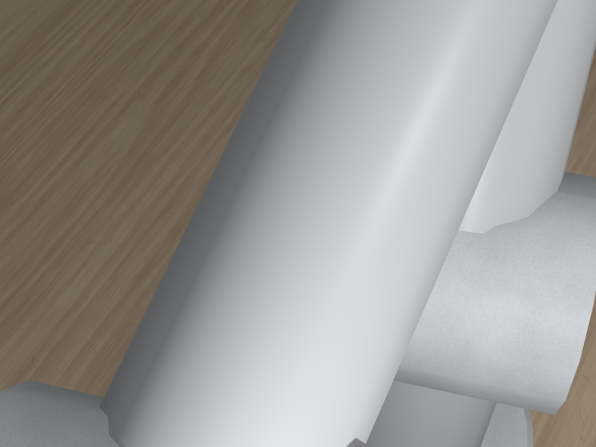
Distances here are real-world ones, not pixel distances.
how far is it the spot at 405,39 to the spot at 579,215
Around 13.2 cm
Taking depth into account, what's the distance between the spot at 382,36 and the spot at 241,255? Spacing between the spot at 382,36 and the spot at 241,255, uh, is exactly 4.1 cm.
4.1 cm
